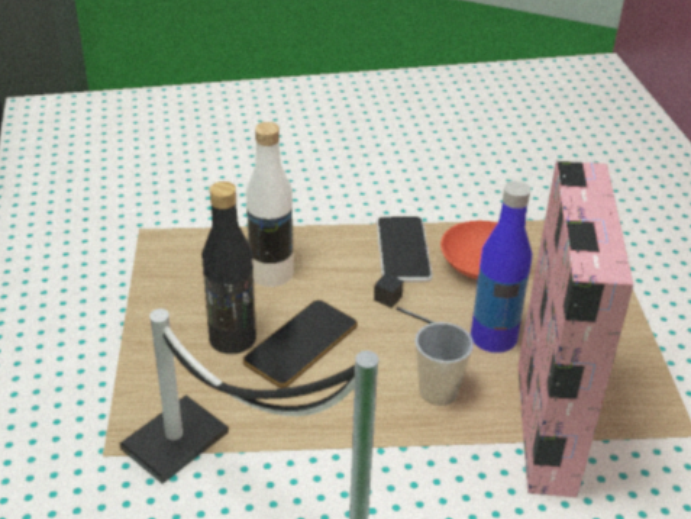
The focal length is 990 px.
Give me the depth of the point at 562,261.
952 millimetres
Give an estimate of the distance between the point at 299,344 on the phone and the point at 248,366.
71 millimetres
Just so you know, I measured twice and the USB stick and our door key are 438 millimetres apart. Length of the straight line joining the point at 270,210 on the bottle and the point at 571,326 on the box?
464 millimetres
